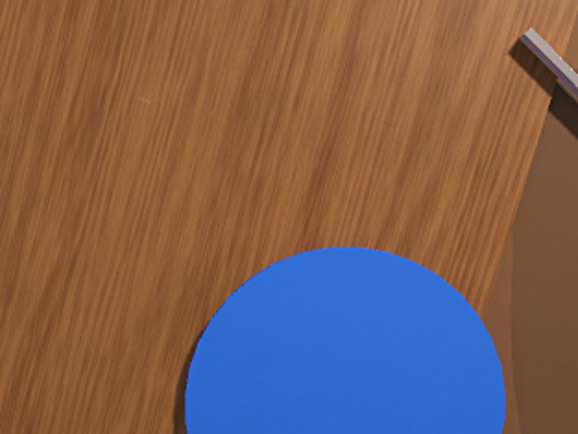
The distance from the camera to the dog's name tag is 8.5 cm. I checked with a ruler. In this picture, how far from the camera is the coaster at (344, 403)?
about 20.1 cm
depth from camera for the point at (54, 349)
about 19.9 cm
